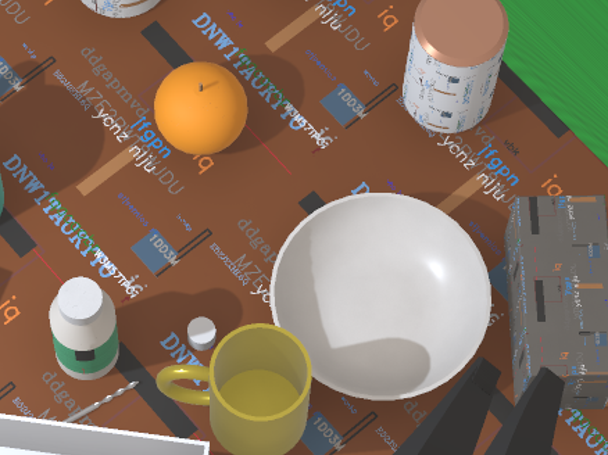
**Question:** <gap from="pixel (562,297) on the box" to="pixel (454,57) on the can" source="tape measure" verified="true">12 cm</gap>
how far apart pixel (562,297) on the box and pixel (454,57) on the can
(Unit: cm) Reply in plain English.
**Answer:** Straight line: 12 centimeters.

